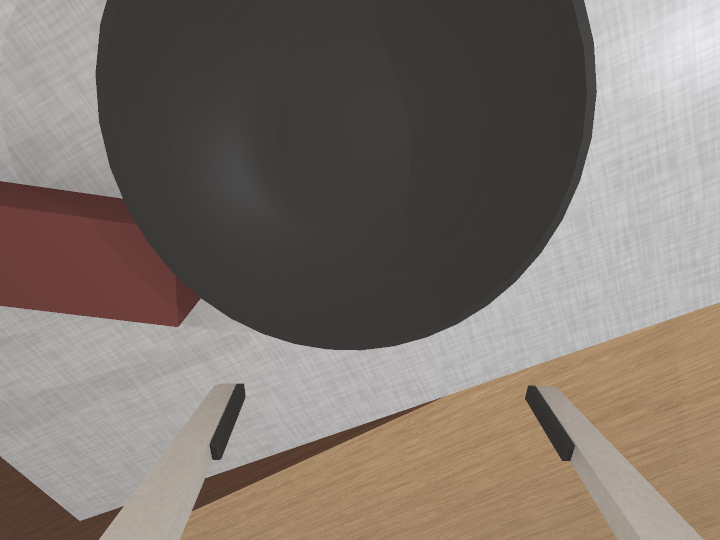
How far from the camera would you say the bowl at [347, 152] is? 16.7 cm.
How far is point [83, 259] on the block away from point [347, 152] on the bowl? 12.2 cm.
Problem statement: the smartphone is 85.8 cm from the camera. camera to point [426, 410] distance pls 138.6 cm.
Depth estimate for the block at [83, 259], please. 15.9 cm.
